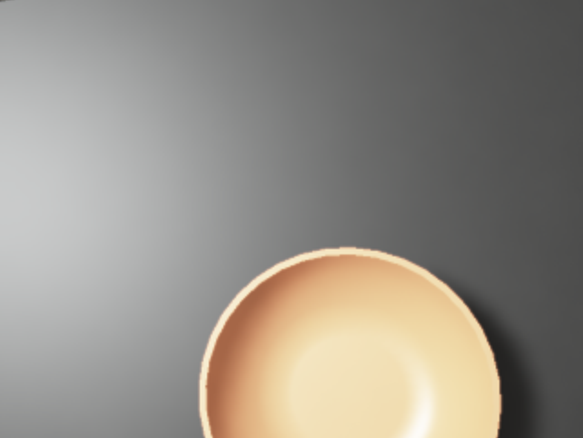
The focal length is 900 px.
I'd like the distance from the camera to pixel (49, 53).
492 mm
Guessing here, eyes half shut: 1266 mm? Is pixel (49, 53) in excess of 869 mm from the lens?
no
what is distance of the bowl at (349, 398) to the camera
441 mm
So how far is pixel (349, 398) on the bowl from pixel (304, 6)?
205 mm
